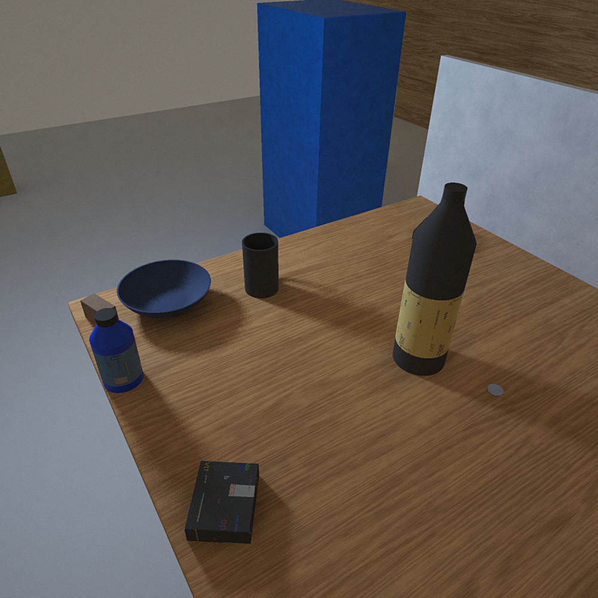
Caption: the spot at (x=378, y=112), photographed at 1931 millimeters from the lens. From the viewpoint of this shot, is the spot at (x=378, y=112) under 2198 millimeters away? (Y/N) Y
